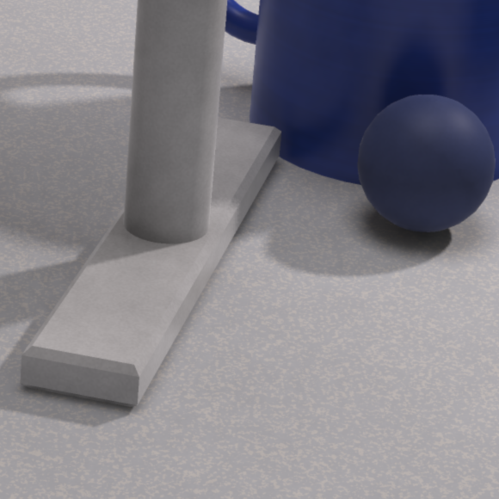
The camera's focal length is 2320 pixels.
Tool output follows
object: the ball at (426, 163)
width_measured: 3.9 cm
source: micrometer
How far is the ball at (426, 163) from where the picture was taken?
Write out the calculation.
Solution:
Physical span = 3.9 cm (as stated)
Edge pixels: (363, 188), (489, 137)
Span in the image = √((489 − 363)² + (188 − 137)²) = 136 px
Distance = focal length × physical span / span in the image = 2320 × 3.9 / 136 = 66.5 cm
